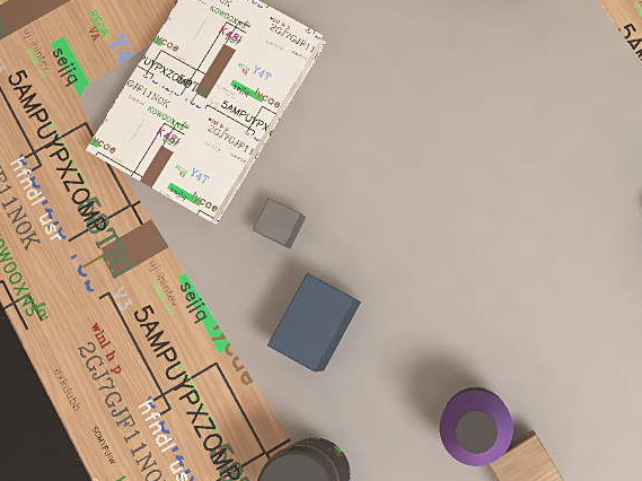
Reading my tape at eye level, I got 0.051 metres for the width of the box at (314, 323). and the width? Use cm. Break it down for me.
Real size ≈ 5.1 cm (as stated)
No estimate is needed, so the answer is 5.1 cm.
